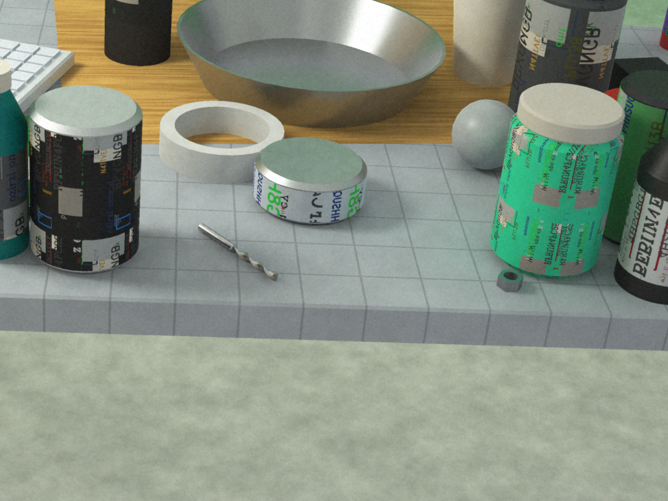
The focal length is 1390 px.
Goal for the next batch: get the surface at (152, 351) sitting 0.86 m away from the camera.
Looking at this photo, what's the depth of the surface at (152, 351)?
It's about 2.396 m away.

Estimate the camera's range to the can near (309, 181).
Depth: 1.013 m.

